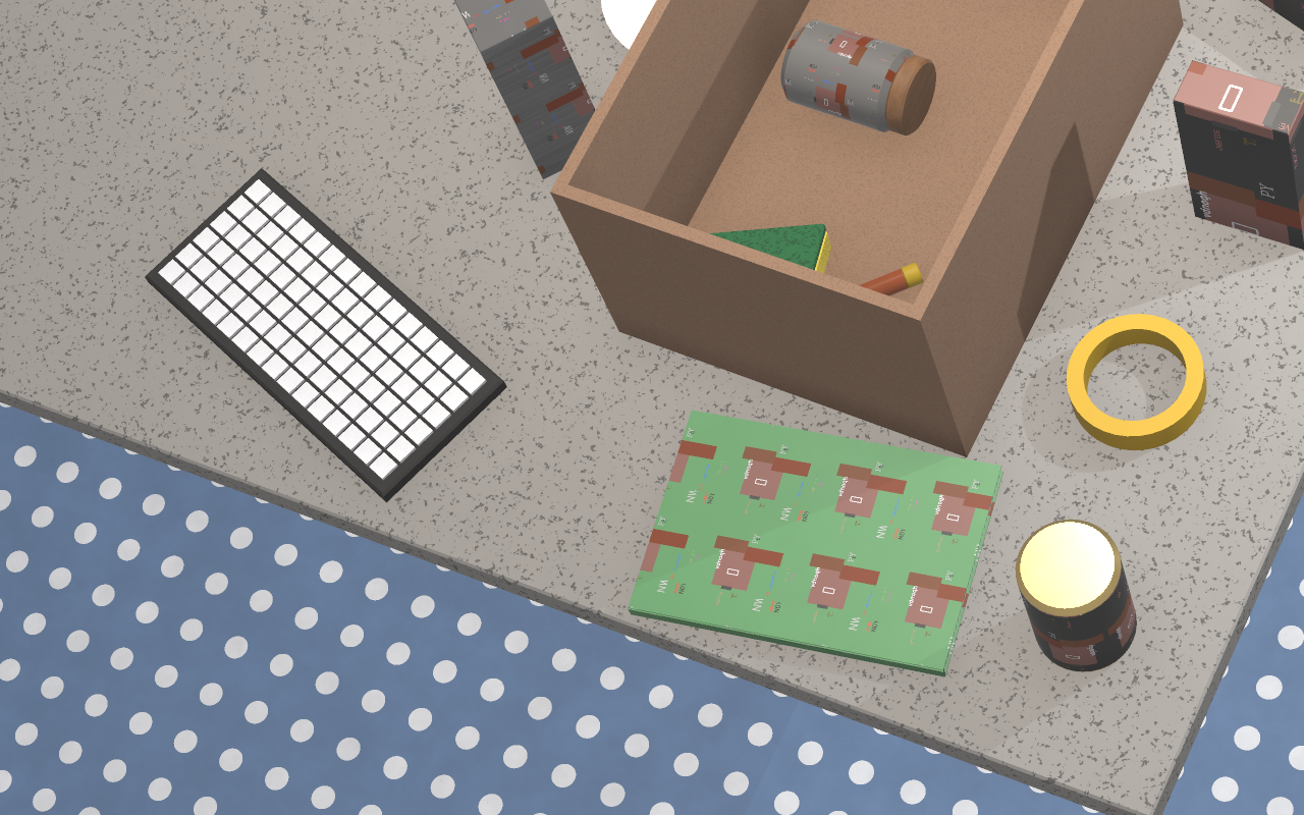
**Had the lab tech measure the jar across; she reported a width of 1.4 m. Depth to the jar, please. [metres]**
2.88 m.

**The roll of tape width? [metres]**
0.1 m.

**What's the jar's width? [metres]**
Roughly 0.07 m. The 1.4 m figure must have the wrong number or unit.

